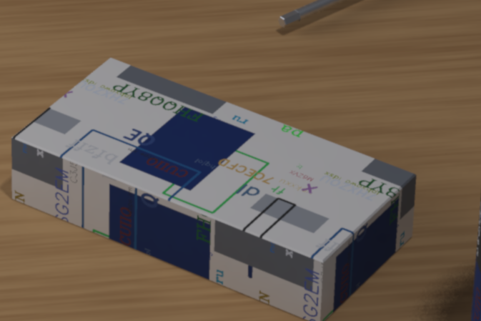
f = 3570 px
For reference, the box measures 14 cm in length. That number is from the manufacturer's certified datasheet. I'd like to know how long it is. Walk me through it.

Actual span = 14.0 cm (your figure)
So the length is 14.0 cm.
